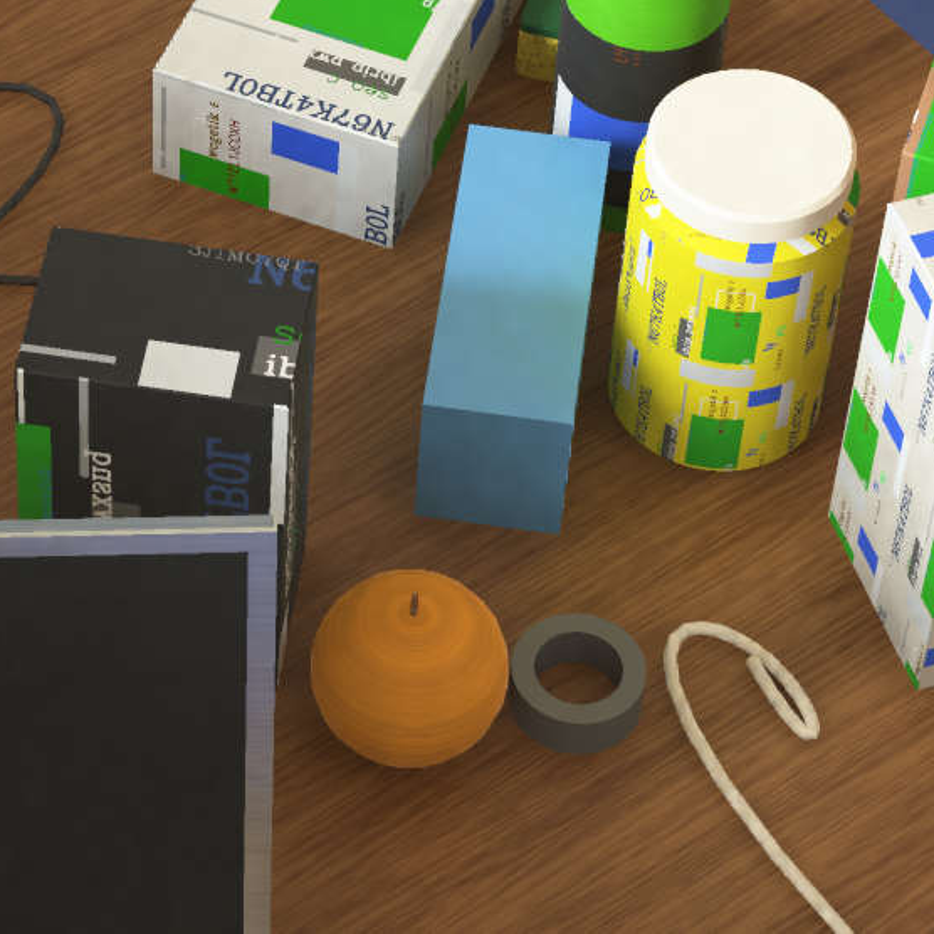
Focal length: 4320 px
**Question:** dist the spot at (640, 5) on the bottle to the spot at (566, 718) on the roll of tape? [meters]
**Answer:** 0.27 m

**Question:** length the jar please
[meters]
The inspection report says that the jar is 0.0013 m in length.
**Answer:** Roughly 0.16 m. The 0.0013 m figure must have the wrong number or unit.

